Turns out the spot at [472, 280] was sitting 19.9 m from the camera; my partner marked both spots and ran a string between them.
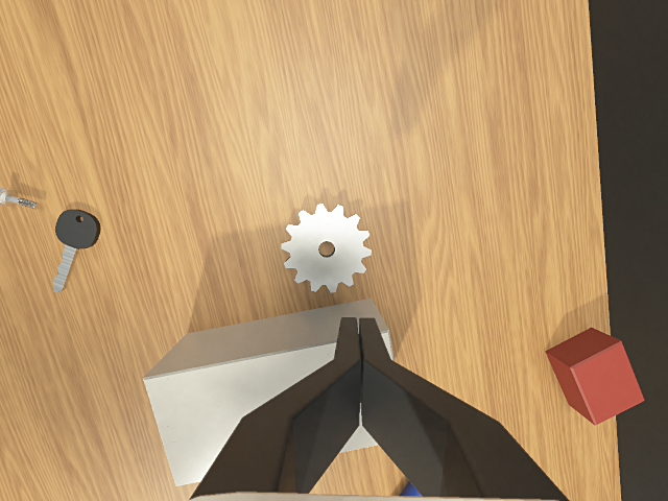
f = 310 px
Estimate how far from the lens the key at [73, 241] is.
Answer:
Roughly 17.8 centimeters.
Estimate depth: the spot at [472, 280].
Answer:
I think there's been a mix-up: it looks like 19.9 centimeters, not 19.9 m.
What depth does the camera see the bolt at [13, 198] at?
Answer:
It's about 17 centimeters away.
